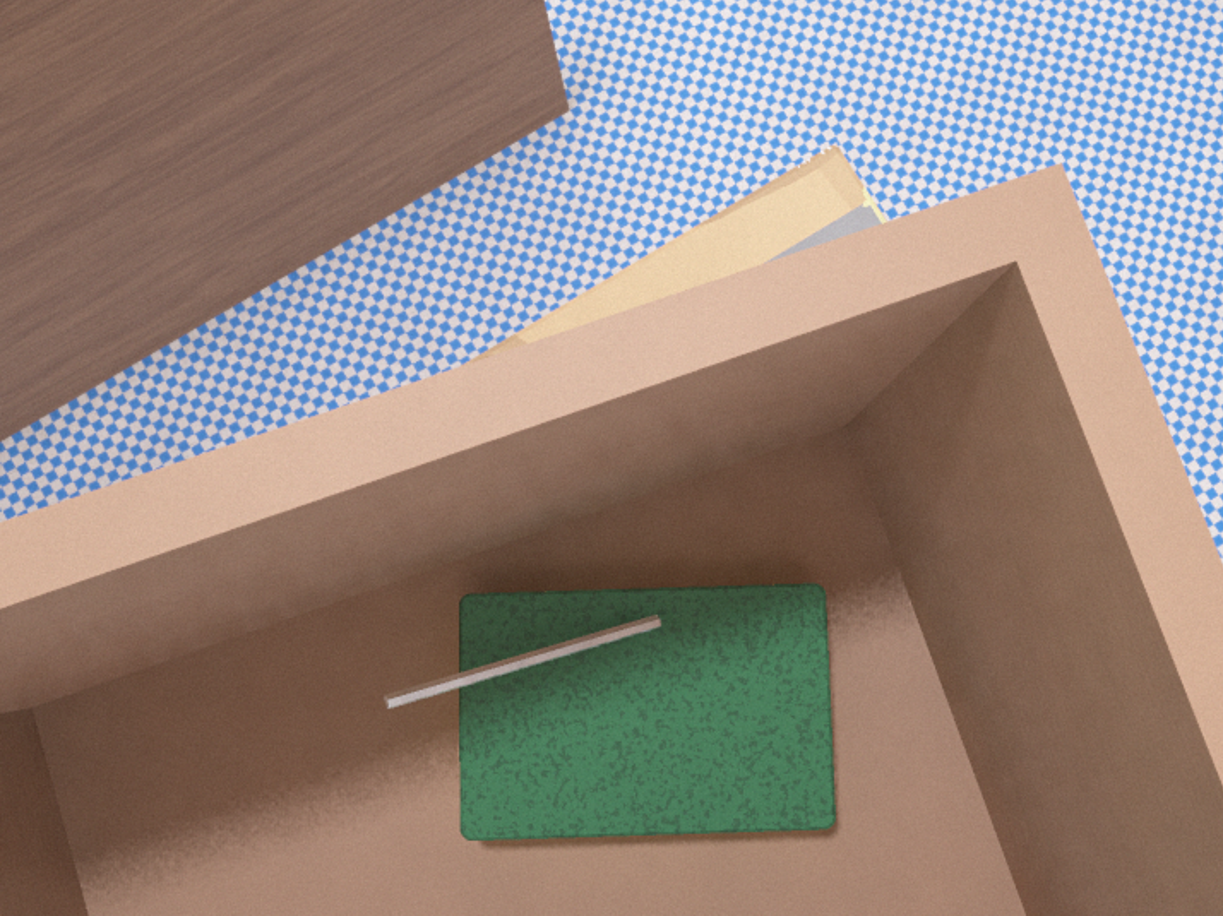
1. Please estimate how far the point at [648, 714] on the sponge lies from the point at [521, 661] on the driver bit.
~44 mm
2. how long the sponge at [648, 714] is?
~110 mm
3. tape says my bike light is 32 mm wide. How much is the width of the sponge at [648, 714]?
~71 mm
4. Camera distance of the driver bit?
~368 mm
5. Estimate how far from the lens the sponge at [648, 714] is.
~386 mm
